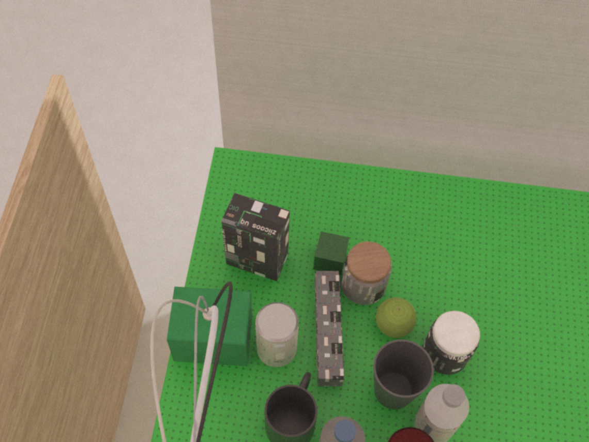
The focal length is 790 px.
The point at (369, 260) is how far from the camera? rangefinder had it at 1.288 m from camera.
1.288 m

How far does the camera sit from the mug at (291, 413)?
1.257 m

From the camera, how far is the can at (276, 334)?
1.196 m

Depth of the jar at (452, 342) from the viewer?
1.223 m

